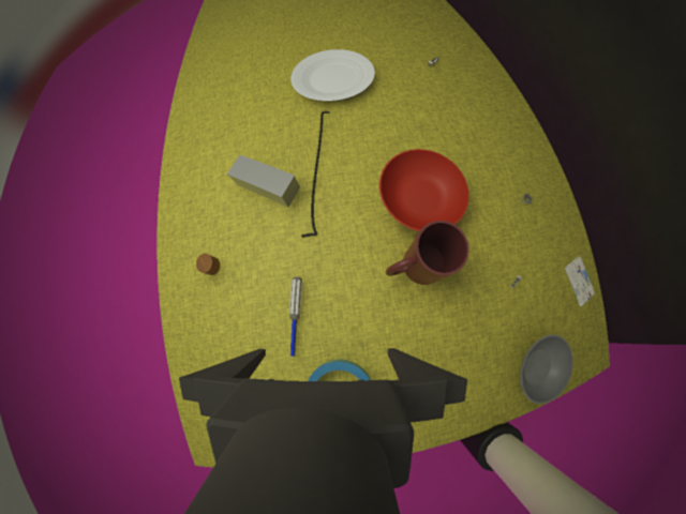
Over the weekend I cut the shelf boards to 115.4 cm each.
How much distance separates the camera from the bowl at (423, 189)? 45 cm
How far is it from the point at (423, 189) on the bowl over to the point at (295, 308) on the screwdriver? 29 cm
